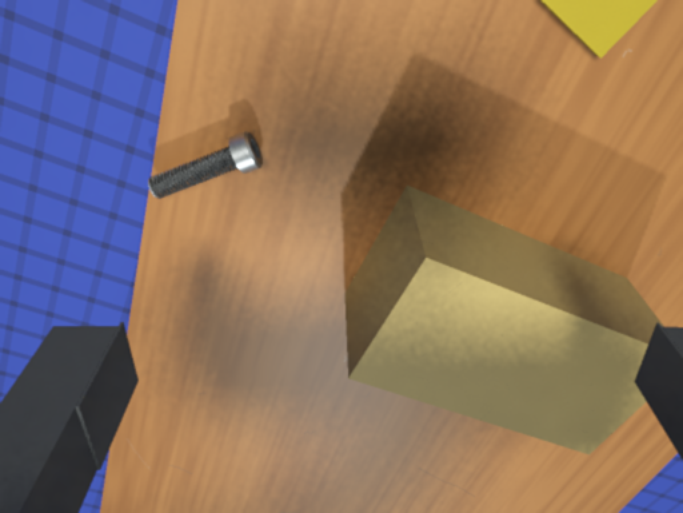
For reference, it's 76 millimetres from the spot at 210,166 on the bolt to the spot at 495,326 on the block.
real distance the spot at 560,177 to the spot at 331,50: 67 millimetres
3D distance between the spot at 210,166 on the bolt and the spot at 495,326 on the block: 76 millimetres
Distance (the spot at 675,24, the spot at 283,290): 116 millimetres
